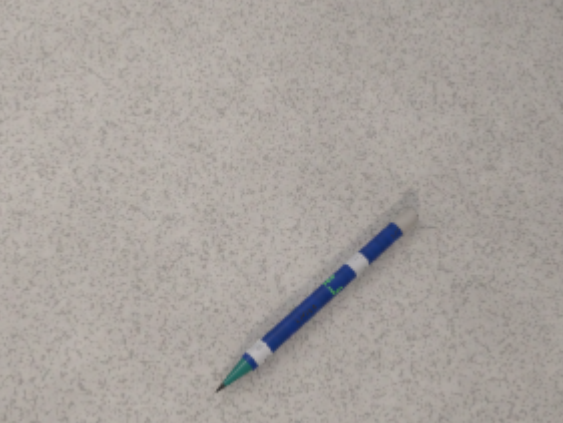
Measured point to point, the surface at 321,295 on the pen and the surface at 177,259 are 7.5cm apart.
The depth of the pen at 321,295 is 33cm.
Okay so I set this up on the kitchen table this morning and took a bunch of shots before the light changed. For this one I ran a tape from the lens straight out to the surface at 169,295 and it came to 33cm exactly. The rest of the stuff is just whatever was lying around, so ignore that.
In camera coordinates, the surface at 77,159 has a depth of 35.7cm.
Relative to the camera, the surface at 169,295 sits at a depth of 33cm.
